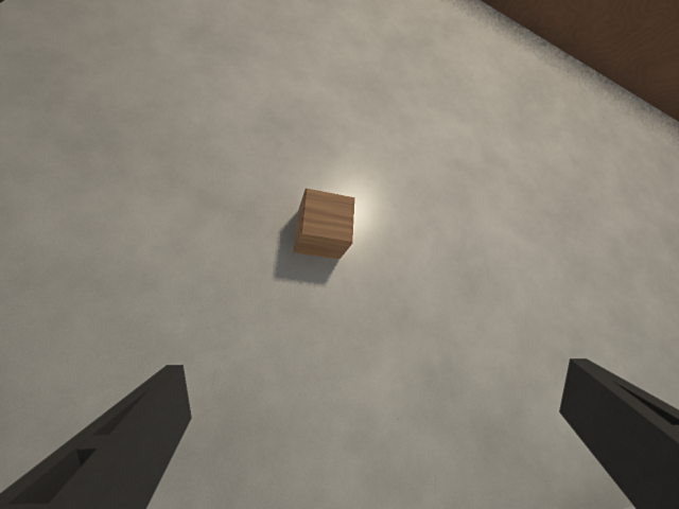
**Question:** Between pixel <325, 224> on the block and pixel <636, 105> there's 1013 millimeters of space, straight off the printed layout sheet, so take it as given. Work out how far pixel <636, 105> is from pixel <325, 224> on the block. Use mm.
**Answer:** 1013

